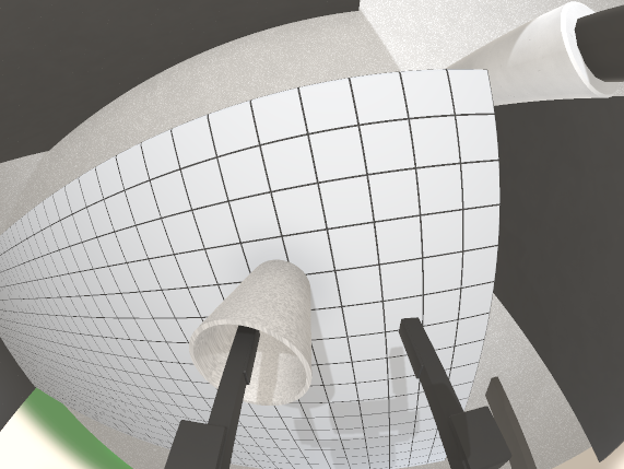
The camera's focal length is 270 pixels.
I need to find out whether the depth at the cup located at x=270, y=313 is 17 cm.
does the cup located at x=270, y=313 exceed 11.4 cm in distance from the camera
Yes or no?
yes
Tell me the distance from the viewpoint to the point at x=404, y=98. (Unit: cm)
~16.2 cm
